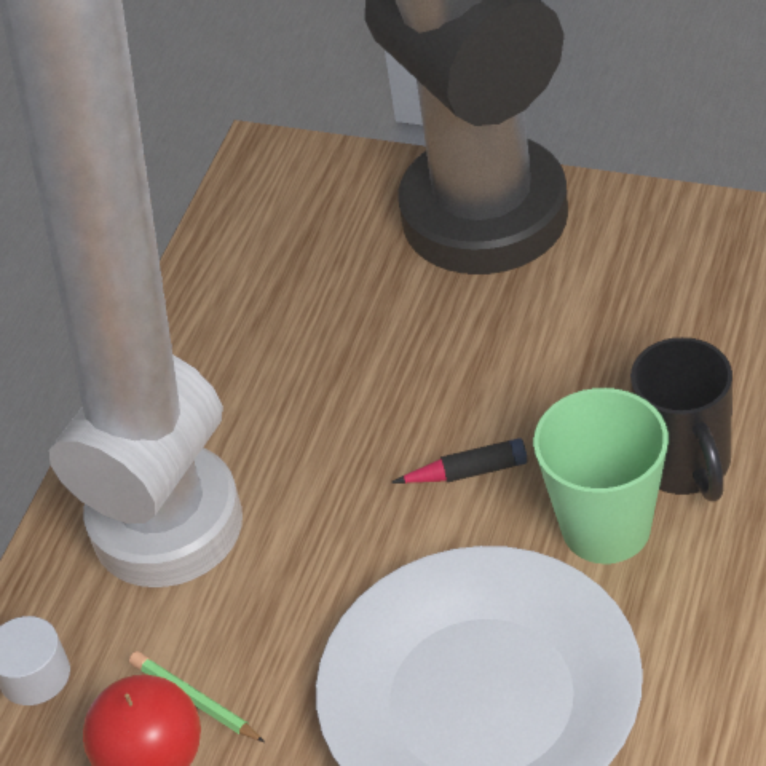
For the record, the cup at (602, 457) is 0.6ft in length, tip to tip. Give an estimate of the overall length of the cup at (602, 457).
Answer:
It's 0.6ft long.
